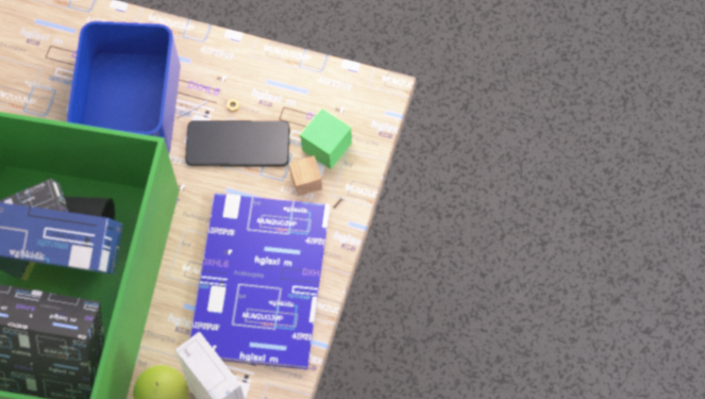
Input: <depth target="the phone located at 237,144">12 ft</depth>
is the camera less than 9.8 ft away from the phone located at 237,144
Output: No
